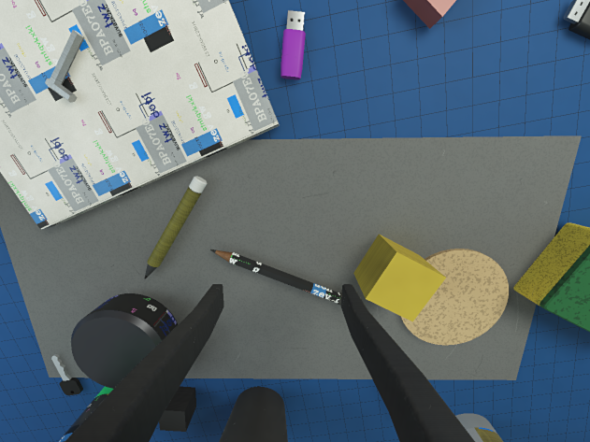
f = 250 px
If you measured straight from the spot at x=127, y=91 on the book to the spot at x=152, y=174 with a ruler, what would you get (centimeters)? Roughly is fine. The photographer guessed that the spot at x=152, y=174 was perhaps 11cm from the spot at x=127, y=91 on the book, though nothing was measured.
6
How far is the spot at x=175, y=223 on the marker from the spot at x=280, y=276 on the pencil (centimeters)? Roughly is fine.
10
